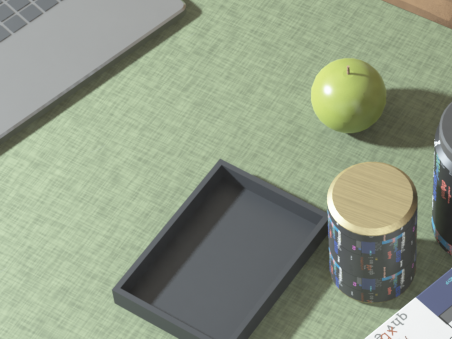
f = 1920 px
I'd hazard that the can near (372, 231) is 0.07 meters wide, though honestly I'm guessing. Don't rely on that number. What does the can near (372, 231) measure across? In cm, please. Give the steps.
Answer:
Depth ~ 157.8 cm
Opposite edges: (328, 232), (417, 232)
Span in pixels = 417 - 328 = 89 px
Actual span = depth * span in pixels / focal length = 157.8 * 89 / 1920 = 7.3 cm
